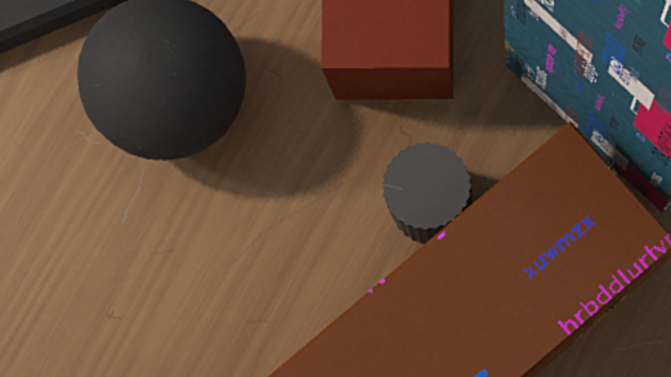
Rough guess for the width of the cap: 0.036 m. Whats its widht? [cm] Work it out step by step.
Distance ~ 39.0 cm
Edges: (392, 214), (458, 158)
Span in pixels = sqrt((458 - 392)**2 + (214 - 158)**2) = 87 px
Focal length ~ 1540 px
True span = distance * span in pixels / focal length = 39.0 * 87 / 1540 = 2.2 cm
